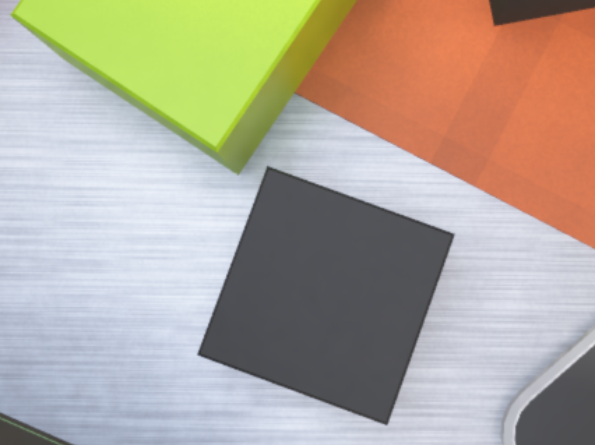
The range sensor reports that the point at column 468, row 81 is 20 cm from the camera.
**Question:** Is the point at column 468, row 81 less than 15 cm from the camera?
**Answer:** No

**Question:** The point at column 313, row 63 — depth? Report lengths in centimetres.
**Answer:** 20

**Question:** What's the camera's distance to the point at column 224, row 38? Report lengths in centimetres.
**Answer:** 17

